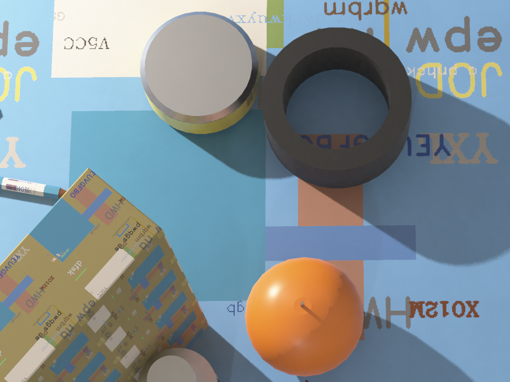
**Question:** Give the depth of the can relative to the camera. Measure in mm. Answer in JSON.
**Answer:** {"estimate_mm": 1185}

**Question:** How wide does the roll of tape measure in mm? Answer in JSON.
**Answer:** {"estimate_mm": 105}

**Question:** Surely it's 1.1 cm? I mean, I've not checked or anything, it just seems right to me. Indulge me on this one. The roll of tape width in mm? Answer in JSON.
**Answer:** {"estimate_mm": 105}

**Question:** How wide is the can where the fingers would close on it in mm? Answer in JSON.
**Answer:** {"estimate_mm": 84}

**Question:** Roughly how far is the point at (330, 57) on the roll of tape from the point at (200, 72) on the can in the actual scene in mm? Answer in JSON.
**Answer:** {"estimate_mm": 94}

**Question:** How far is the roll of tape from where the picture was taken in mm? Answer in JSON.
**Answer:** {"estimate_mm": 1194}

